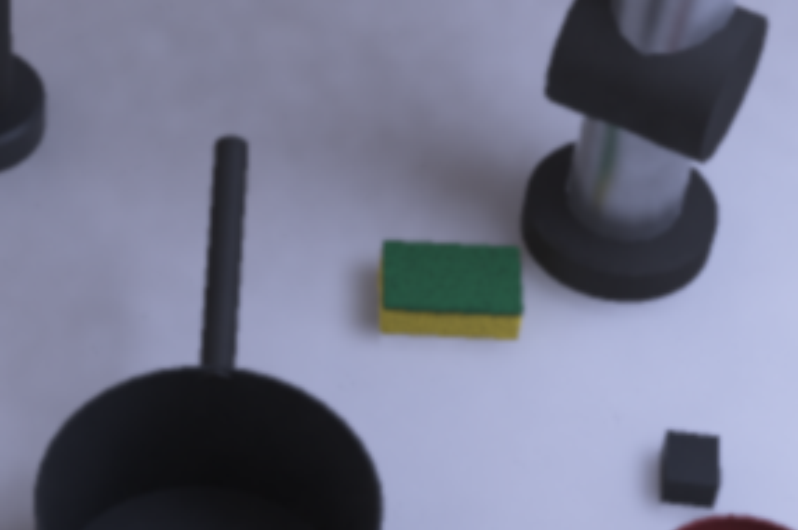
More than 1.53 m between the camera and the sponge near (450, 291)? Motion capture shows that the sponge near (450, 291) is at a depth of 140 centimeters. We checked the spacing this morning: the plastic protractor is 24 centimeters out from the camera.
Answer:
No.
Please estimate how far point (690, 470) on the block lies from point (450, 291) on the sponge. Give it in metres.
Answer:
Straight line: 0.17 m.
